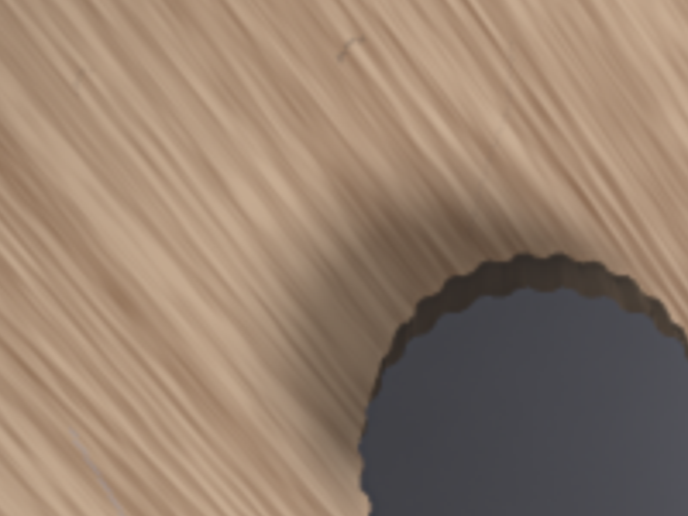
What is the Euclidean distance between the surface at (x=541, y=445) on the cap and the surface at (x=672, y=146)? about 45 millimetres
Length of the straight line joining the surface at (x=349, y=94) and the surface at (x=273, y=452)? about 53 millimetres
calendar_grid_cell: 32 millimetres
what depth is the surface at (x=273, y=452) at about 191 millimetres
